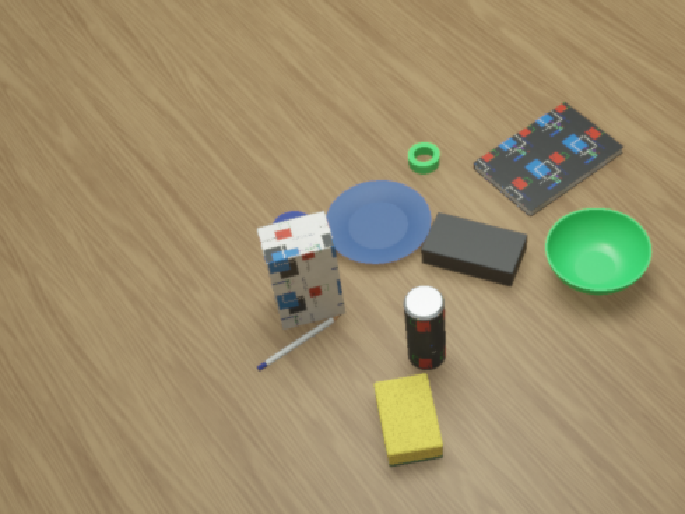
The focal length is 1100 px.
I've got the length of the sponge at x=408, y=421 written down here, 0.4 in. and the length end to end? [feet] 0.4 in can't be right. It looks like about 0.4 feet.
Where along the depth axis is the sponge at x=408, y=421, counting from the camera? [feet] 4.7 feet
